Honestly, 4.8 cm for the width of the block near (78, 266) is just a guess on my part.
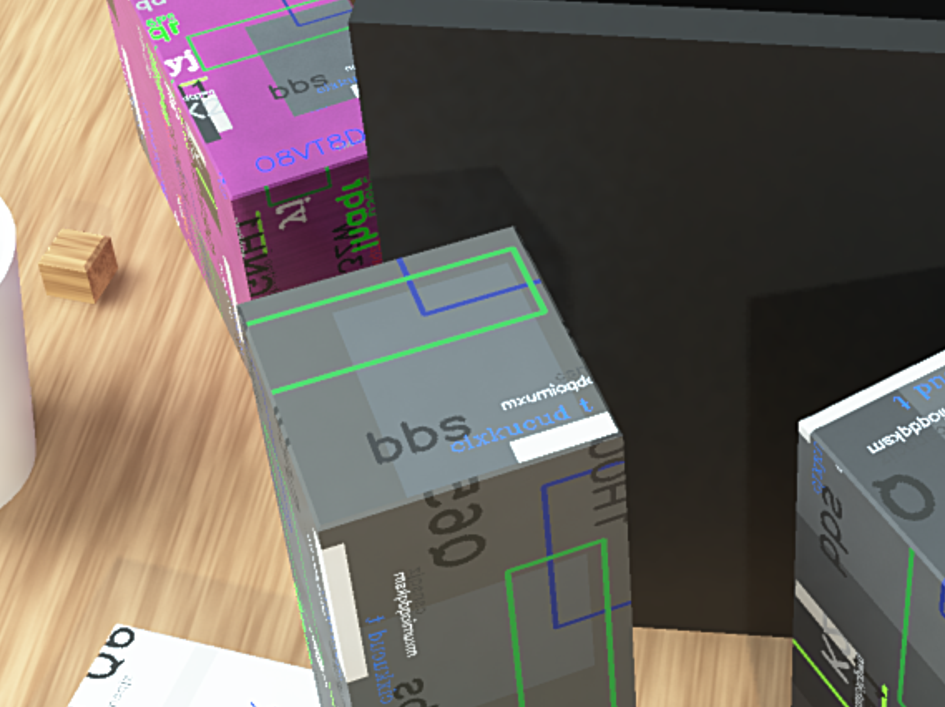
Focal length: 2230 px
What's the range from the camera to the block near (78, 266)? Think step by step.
True size ≈ 2.4 cm
Edges: (41, 259), (114, 272)
Size in the image = sqrt((114 - 41)^2 + (272 - 259)^2) = 74 px
Depth = focal length * true size / size in the image = 2230 * 2.4 / 74 = 72.3 cm
